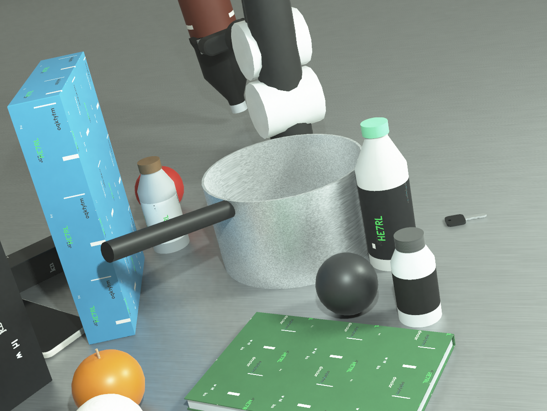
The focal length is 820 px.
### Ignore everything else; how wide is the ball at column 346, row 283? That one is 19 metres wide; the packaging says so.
That 19 metres doesn't fit this picture. I'd estimate 0.065 metres.

